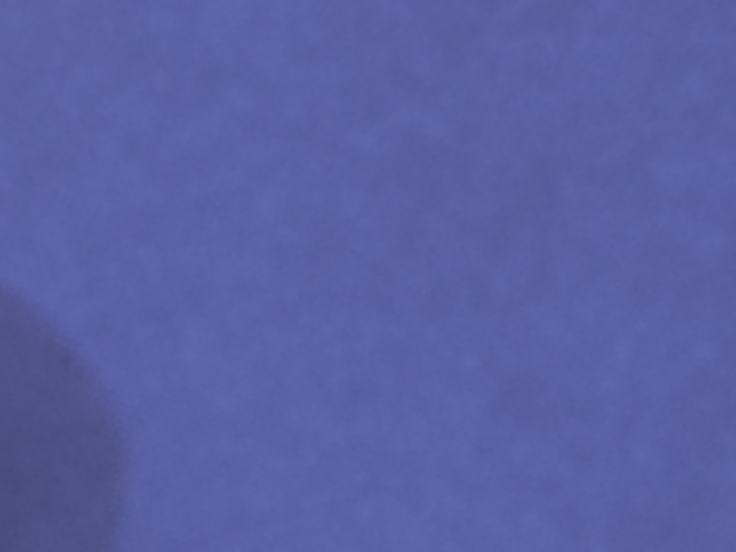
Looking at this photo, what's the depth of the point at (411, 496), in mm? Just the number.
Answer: 96
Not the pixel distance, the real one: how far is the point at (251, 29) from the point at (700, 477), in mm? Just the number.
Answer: 78
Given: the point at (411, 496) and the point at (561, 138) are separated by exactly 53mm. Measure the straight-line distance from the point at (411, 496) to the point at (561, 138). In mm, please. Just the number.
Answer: 53
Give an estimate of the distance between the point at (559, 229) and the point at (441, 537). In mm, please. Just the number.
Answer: 51
